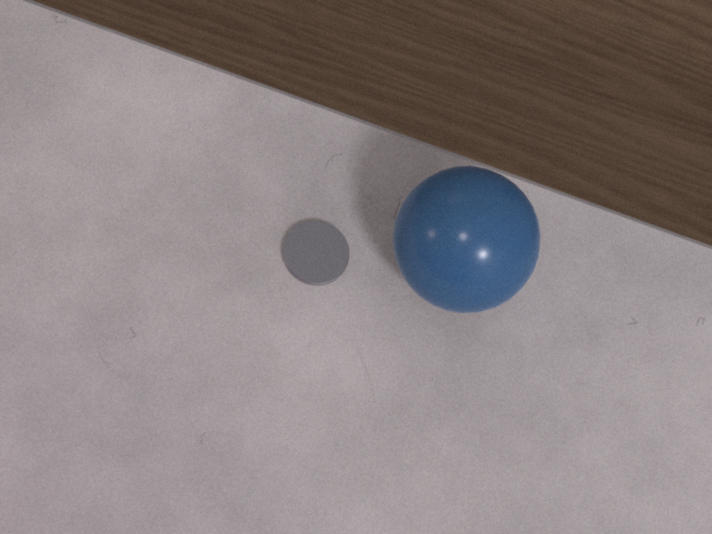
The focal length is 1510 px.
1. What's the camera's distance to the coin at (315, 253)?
17.8 inches
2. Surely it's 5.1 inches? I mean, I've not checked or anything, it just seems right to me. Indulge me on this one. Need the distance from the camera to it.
17.8 inches
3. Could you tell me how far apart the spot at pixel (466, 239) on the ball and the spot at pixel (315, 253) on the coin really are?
2.2 inches
